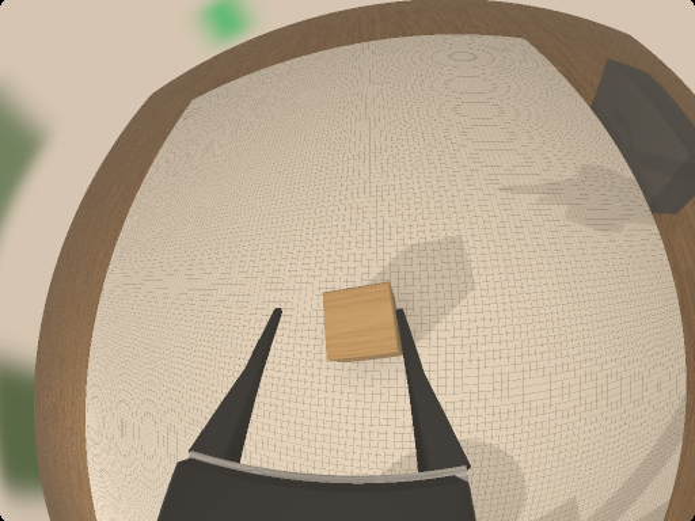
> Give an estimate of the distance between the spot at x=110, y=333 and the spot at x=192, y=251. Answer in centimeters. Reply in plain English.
In the real scene, the spot at x=110, y=333 and the spot at x=192, y=251 are separated by 29.1 centimetres, point to point.
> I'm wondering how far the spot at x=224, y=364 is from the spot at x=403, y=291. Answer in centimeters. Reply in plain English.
The spot at x=403, y=291 and the spot at x=224, y=364 are 24.7 centimetres apart.
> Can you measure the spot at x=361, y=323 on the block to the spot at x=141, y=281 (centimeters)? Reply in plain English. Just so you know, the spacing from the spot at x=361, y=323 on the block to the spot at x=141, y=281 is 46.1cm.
The spot at x=361, y=323 on the block and the spot at x=141, y=281 are 46.1 centimetres apart.
